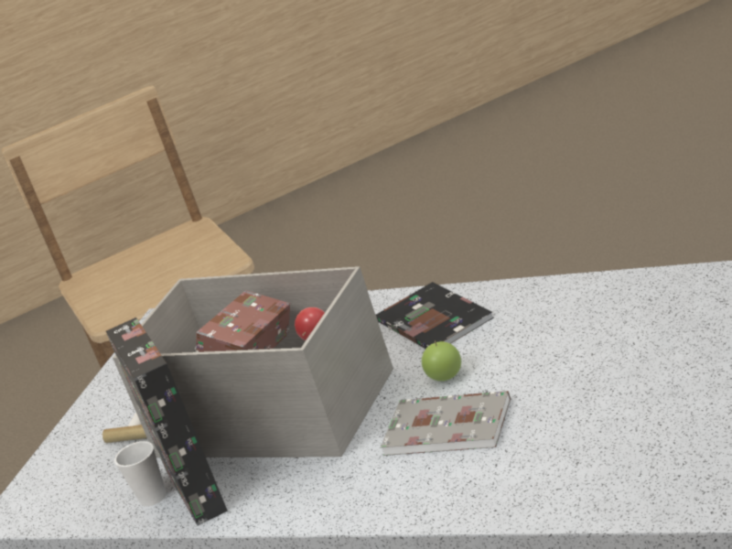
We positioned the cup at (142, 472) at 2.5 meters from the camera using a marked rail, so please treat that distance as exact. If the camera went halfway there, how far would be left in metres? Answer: It works out to 1.25 meters.
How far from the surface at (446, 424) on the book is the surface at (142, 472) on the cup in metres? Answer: I get 0.52 meters.
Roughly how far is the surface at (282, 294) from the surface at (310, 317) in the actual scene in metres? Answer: It comes to 0.15 meters.
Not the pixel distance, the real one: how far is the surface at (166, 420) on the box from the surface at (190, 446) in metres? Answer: 0.06 meters
